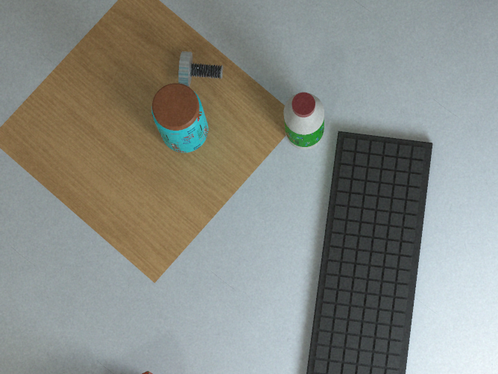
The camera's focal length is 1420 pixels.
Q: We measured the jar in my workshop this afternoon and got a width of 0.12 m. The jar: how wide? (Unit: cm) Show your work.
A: Physical size ≈ 12.0 cm, as given
Answer: 12.0 cm
